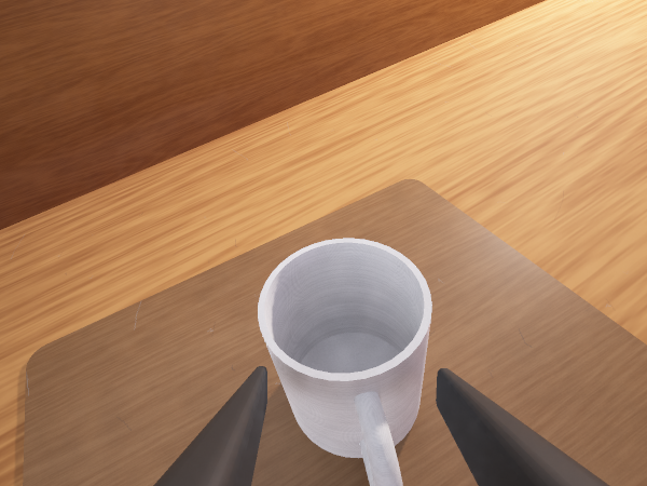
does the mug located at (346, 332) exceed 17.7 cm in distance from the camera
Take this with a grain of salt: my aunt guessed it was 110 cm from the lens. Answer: Yes
